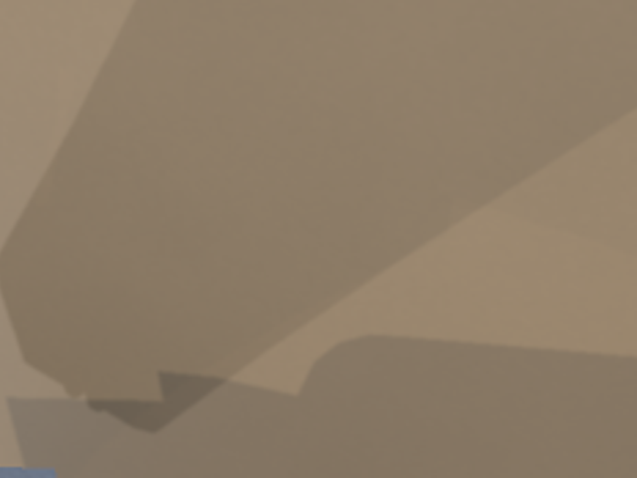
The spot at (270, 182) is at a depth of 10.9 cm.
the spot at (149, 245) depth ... 11.5 cm
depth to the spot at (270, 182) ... 10.9 cm
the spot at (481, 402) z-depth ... 12 cm
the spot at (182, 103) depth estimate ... 10.6 cm
